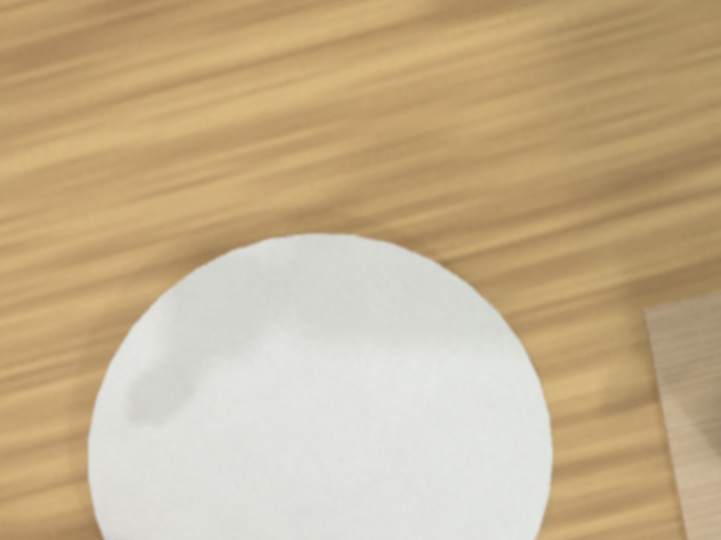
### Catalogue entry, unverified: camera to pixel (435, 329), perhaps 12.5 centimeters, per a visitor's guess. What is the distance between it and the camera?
17.8 centimeters

